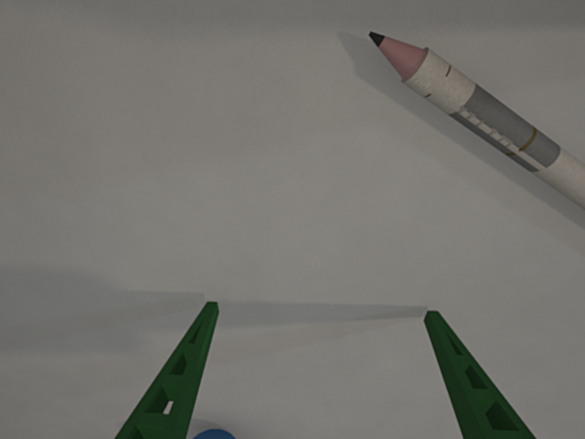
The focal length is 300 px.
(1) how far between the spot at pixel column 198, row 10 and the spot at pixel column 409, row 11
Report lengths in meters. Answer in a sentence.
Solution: The direct distance between the spot at pixel column 198, row 10 and the spot at pixel column 409, row 11 works out to 0.049 metres.
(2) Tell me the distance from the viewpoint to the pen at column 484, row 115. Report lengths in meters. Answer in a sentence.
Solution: The pen at column 484, row 115 has a depth from the camera of 0.073 metres.
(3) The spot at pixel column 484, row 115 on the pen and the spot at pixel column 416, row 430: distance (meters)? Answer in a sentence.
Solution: Between the spot at pixel column 484, row 115 on the pen and the spot at pixel column 416, row 430, the distance is 0.182 metres.
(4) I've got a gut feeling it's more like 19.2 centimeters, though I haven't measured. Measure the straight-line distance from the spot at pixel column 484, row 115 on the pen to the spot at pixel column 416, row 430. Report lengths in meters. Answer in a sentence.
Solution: Between the spot at pixel column 484, row 115 on the pen and the spot at pixel column 416, row 430, the distance is 0.182 metres.
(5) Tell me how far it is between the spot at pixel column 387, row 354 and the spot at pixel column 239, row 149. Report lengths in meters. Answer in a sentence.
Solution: The vector from the spot at pixel column 387, row 354 to the spot at pixel column 239, row 149 has a length of 0.113 metres.
